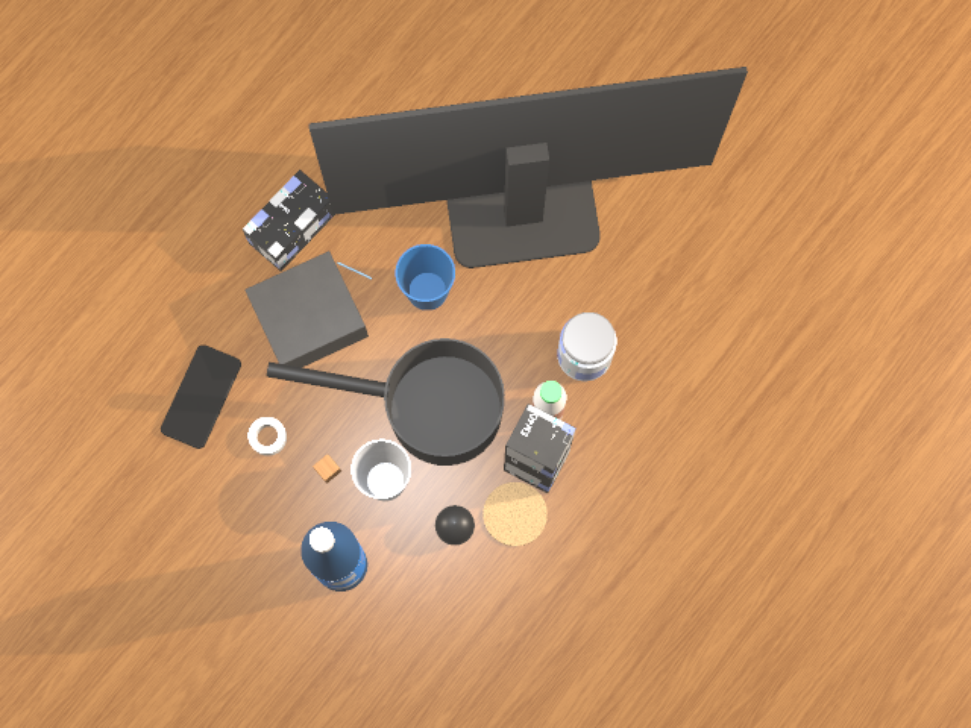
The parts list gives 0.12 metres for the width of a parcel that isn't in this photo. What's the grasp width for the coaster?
0.09 metres wide.

